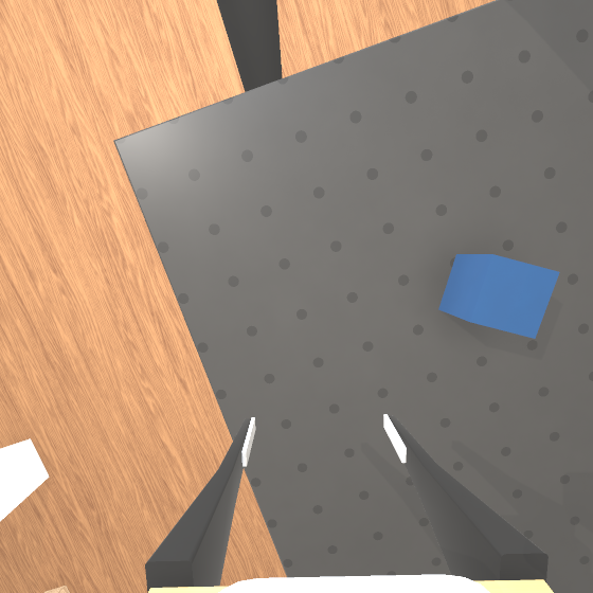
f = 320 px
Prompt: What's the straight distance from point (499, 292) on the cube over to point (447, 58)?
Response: 197 mm

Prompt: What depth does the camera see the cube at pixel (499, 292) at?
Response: 234 mm

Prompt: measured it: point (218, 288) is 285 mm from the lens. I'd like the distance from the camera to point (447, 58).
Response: 260 mm

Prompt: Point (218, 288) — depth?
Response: 285 mm

